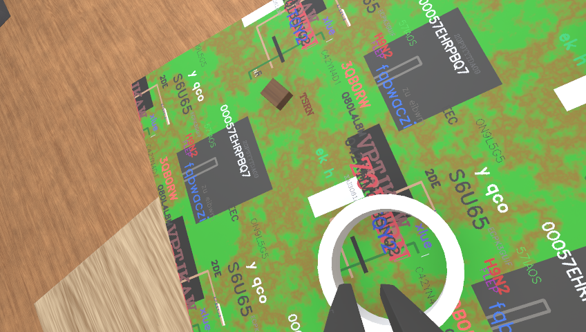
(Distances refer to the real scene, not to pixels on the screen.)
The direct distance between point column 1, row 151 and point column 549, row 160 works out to 1776 mm.
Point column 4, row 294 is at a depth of 1376 mm.
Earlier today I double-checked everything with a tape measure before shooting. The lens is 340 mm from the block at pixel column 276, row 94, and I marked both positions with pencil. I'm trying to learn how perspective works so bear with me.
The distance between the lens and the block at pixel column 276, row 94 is 340 mm.
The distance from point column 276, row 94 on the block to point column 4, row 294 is 1503 mm.
